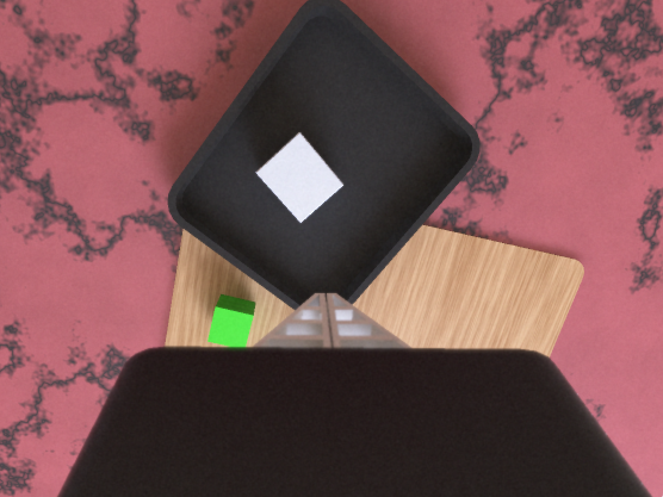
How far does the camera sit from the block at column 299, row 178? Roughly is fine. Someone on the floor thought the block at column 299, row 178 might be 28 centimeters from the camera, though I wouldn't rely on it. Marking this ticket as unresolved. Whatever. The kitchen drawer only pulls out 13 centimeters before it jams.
Roughly 25 centimeters.
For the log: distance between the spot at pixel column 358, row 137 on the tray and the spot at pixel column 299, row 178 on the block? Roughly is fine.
Roughly 6 centimeters in a straight line.
